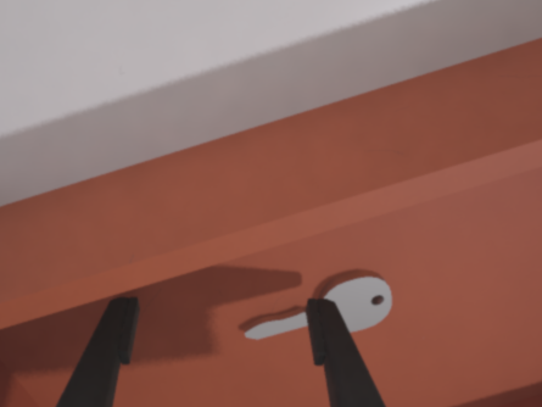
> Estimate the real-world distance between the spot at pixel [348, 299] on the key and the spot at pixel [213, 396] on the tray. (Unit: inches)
2.3 inches
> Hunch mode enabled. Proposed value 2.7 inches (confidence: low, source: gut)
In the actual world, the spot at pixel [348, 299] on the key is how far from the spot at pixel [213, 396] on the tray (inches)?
2.3 inches
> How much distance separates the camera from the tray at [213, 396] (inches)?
5.9 inches
